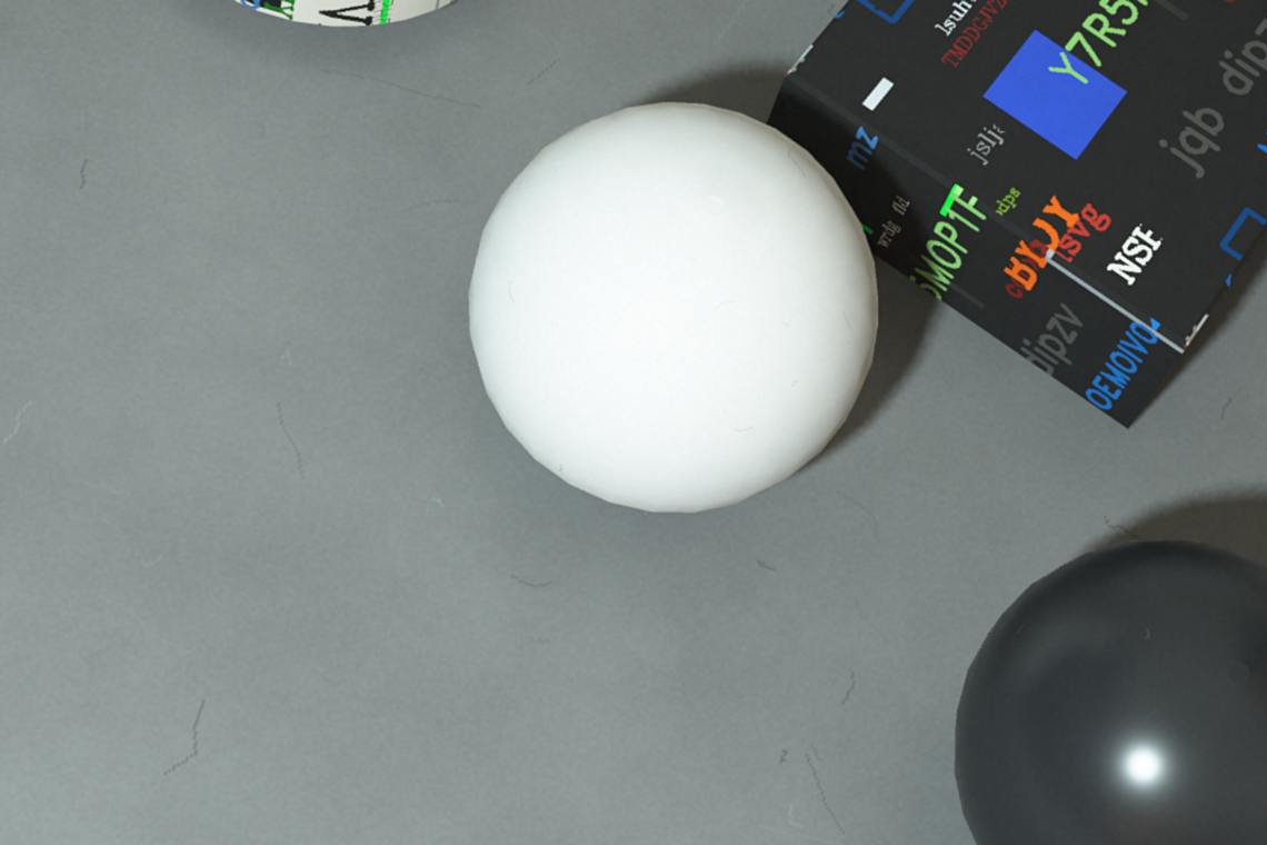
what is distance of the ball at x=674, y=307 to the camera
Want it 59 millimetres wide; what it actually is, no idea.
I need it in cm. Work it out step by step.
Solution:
Physical size ~ 5.5 cm
Endpoints: (469, 307), (877, 307)
Size in pixels = 877 - 469 = 408 px
Focal length ~ 3000 px
Depth = focal length * physical size / size in pixels = 3000 * 5.5 / 408 = 40.4 cm
